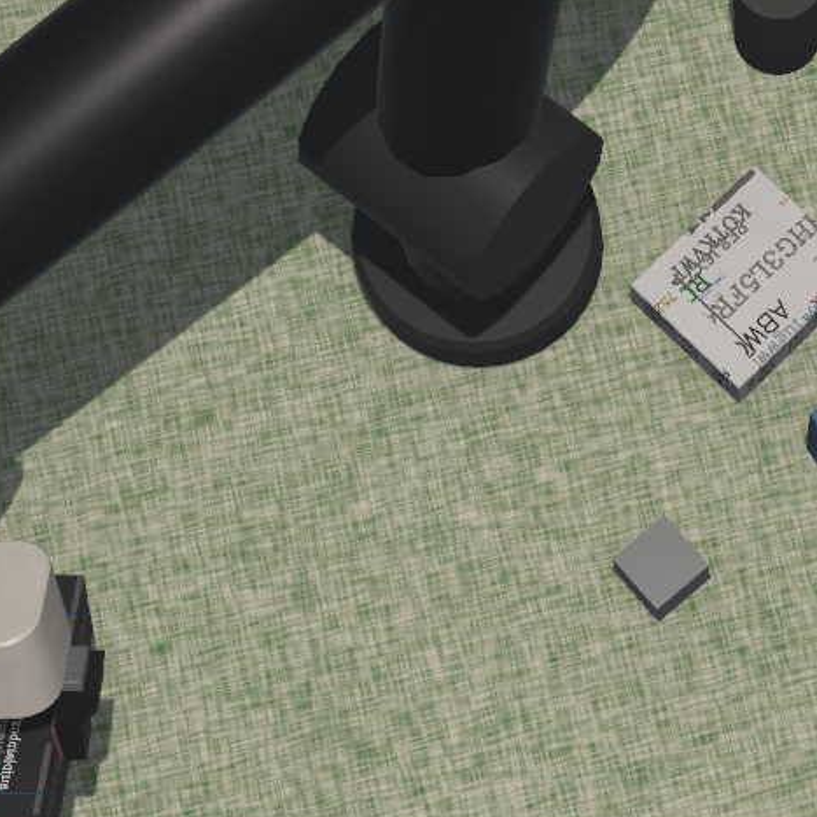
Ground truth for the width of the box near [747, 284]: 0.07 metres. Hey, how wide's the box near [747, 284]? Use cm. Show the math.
Real size = 7.0 cm (your figure)
There's nothing to calculate: the width is 7.0 cm.
